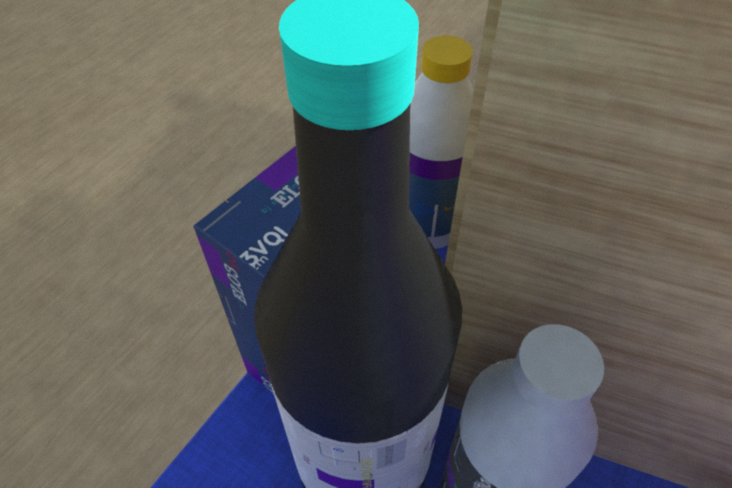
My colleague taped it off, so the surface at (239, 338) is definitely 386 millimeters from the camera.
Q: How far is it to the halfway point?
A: 193 millimeters.
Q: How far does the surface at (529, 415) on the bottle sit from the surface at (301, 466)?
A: 126 millimeters.
